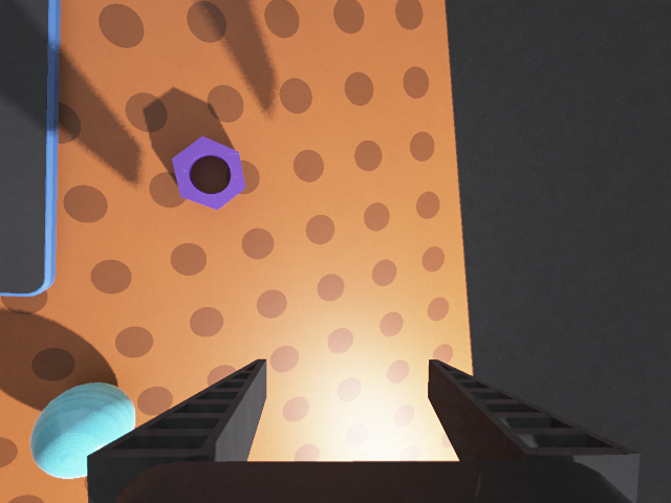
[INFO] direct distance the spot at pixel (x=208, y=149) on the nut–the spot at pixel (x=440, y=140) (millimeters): 149
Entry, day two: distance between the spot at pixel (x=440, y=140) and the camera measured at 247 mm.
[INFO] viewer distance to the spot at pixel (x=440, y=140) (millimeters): 247
